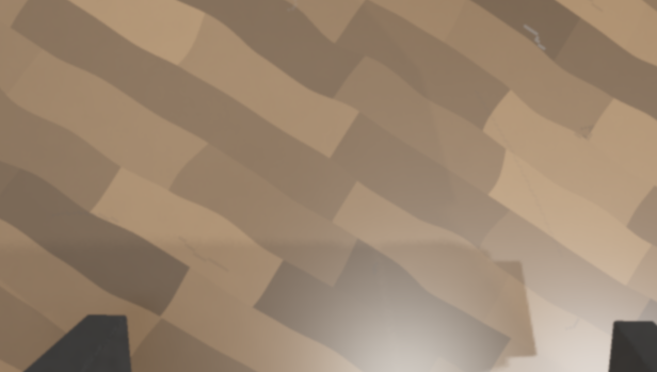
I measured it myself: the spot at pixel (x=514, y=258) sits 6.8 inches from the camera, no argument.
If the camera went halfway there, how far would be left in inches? 3.4 inches
